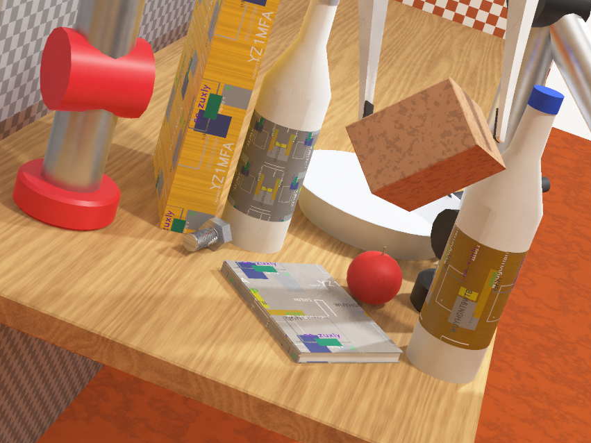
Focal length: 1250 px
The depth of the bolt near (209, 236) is 1340 millimeters.
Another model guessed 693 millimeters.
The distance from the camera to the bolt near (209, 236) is 1340 millimeters.
